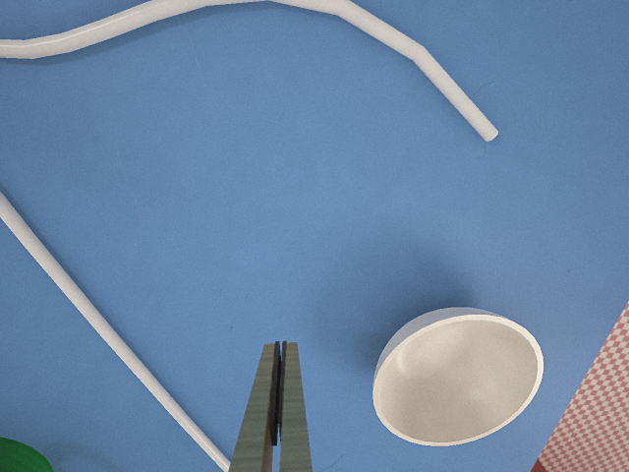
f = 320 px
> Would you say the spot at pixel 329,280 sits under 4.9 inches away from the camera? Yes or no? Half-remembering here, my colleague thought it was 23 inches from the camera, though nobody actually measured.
no
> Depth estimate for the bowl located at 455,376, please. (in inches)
Close to 8 inches.
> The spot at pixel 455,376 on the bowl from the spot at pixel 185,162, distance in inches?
My estimate is 7.9 inches.
